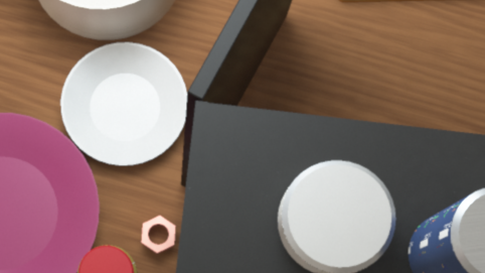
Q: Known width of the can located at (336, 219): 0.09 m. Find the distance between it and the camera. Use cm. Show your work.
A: Real size ~ 9.0 cm (given)
Endpoints: (295, 260), (377, 177)
Size in the image = sqrt((377 - 295)**2 + (260 - 177)**2) = 117 px
Focal length ~ 960 px
Depth = focal length * real size / size in the image = 960 * 9.0 / 117 = 73.8 cm
